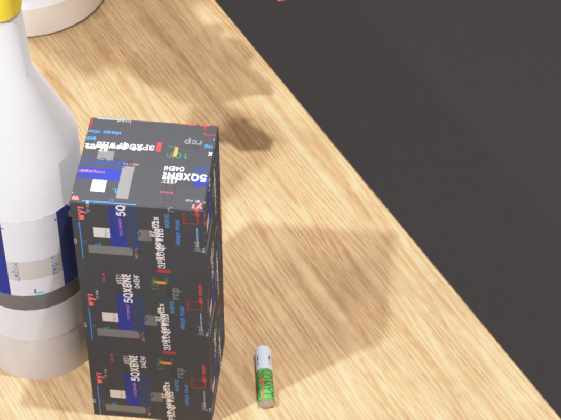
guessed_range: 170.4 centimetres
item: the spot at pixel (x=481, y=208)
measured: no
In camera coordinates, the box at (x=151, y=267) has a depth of 103.3 centimetres.
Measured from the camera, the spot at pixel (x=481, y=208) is 232.8 centimetres away.
